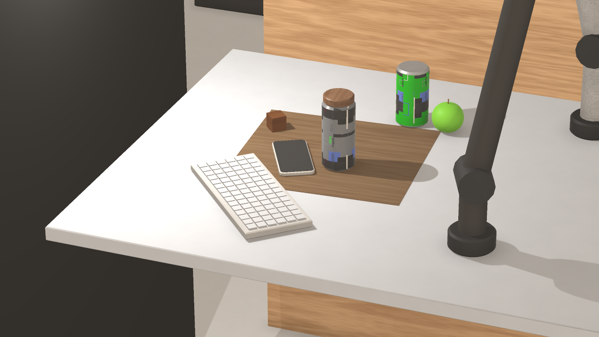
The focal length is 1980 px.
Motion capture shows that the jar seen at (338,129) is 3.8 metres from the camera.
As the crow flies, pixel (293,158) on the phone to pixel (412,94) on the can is 0.3 metres.
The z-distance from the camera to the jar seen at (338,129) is 3.8 metres.
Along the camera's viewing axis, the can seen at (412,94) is 4 metres out.
